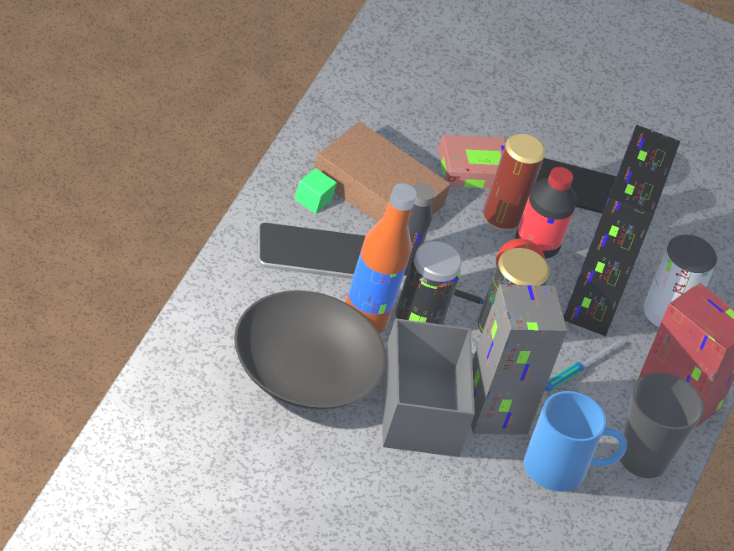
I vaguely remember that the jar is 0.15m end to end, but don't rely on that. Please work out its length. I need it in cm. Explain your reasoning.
Depth ≈ 405.5 cm
Opposite edges: (418, 320), (444, 243)
Apparent size = sqrt((444 - 418)^2 + (320 - 243)^2) = 81 px
Focal length ≈ 3230 px
Real size = depth * apparent size / focal length = 405.5 * 81 / 3230 = 10.2 cm
